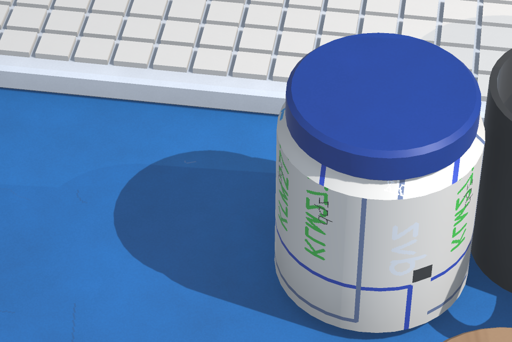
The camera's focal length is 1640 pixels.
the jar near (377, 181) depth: 0.61 m
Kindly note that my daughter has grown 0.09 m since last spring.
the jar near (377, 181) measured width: 0.08 m
